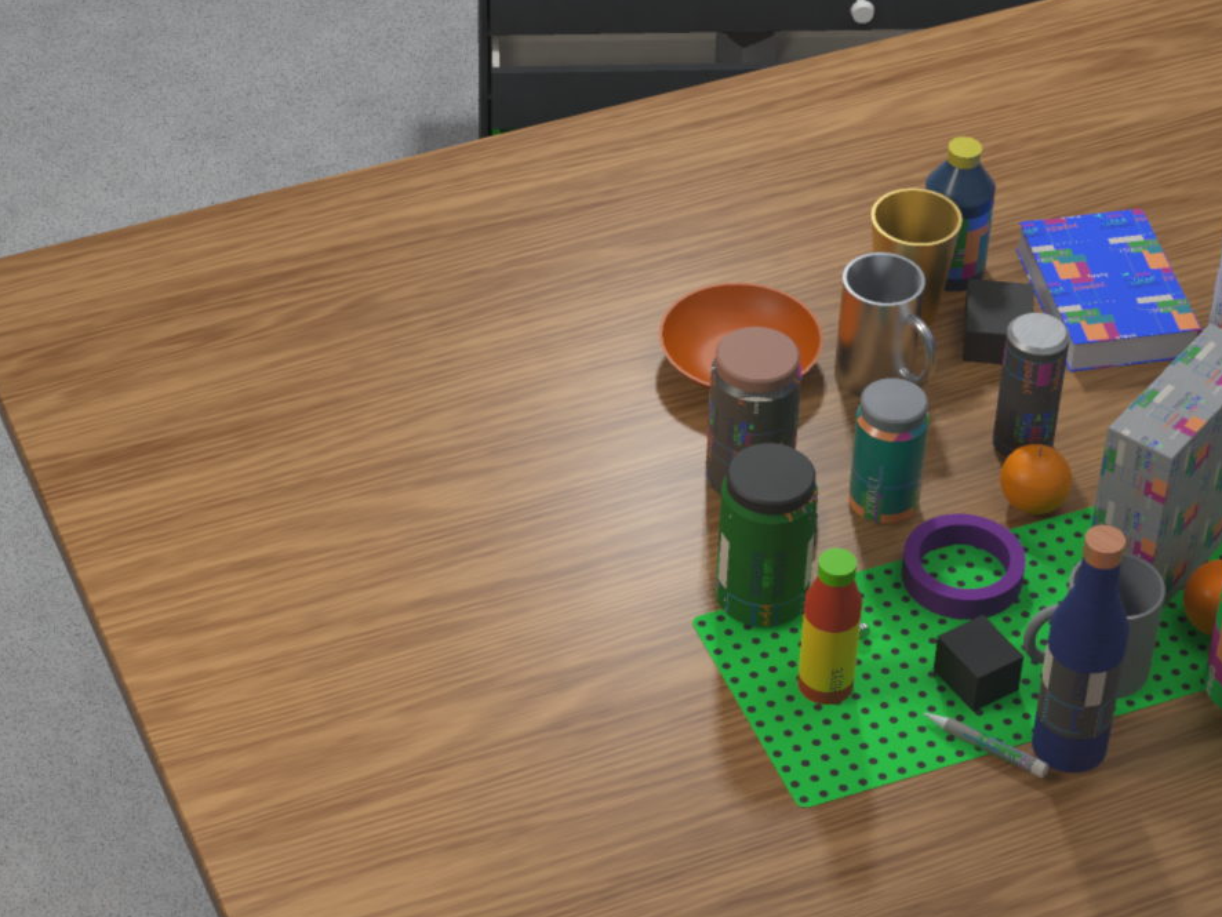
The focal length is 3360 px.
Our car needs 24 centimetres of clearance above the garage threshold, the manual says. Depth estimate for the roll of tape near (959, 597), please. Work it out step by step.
Real size ≈ 9.9 cm
Edge pixels: (904, 558), (1022, 575)
Size in pixels = √((1022 - 904)² + (575 - 558)²) = 119 px
Distance from the camera = focal length × real size / size in pixels = 3360 × 9.9 / 119 = 279.5 cm
